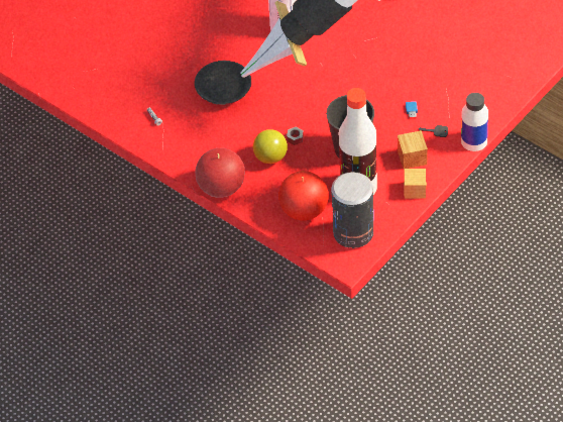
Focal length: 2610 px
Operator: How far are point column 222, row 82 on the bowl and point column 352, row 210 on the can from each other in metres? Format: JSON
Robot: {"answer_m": 0.43}
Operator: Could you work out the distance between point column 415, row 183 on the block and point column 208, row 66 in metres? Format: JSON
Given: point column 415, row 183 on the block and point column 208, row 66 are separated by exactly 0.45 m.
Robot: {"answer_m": 0.45}
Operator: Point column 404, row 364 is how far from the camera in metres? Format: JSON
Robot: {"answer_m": 5.13}
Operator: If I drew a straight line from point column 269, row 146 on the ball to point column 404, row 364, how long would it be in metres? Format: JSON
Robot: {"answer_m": 0.89}
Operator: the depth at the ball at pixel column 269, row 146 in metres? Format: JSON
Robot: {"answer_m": 4.38}
